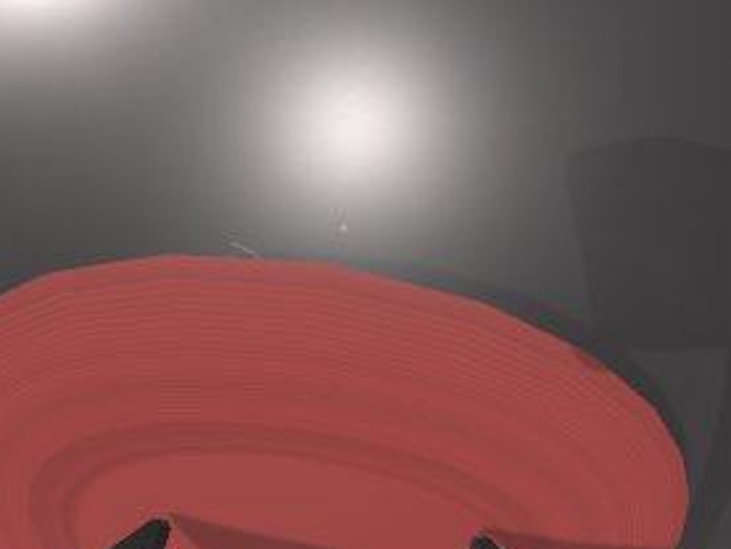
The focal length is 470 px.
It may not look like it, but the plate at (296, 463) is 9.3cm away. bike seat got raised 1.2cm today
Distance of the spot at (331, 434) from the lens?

8.2cm from the camera.

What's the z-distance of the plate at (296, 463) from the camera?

The camera is 9.3cm from the plate at (296, 463).

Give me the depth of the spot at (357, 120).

The depth is 6.6cm.

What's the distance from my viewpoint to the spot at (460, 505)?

The camera is 9.9cm from the spot at (460, 505).

